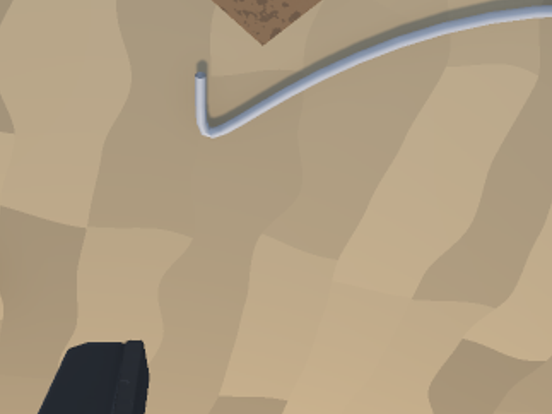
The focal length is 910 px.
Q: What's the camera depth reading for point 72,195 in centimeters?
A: 49.5
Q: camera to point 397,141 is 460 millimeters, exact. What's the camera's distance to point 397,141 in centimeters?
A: 46
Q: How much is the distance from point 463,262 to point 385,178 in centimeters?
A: 8.1
